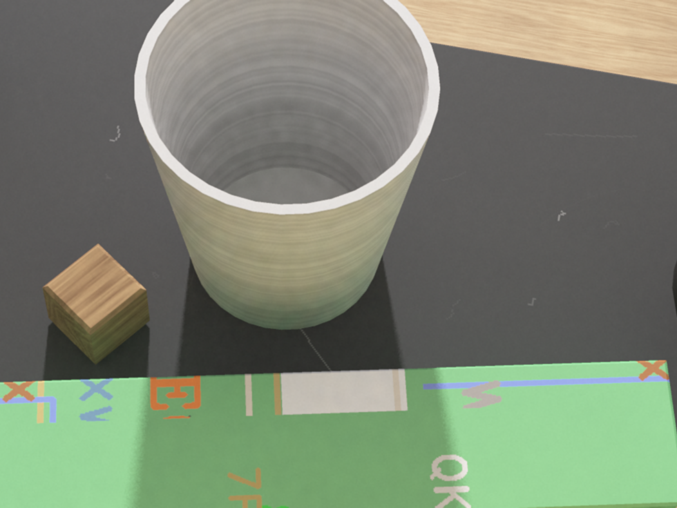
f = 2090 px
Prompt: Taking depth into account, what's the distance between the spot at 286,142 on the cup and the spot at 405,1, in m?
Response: roughly 1.065 metres

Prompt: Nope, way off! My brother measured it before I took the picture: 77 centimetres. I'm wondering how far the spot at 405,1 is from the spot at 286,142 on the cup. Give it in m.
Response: 0.77 metres

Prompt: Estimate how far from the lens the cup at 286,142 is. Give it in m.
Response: roughly 0.471 metres

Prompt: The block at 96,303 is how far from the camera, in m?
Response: roughly 0.445 metres

